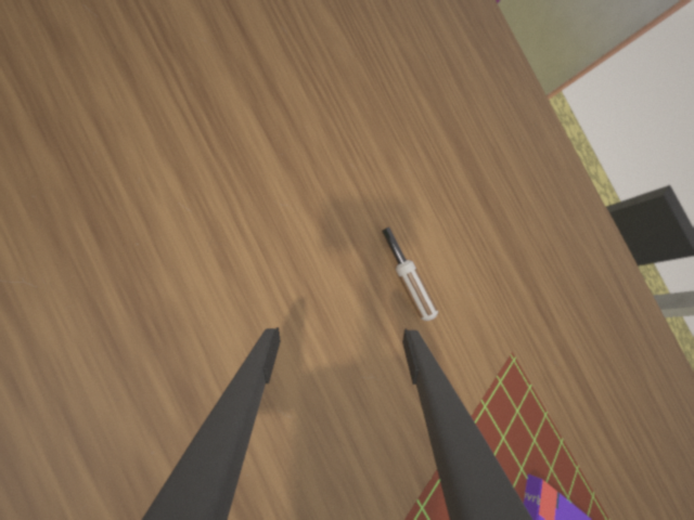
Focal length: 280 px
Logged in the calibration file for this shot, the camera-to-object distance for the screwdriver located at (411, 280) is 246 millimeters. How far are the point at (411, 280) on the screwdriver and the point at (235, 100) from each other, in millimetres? 213
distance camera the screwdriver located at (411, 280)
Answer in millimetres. 246
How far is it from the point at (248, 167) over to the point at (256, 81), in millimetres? 88
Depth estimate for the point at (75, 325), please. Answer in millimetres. 146
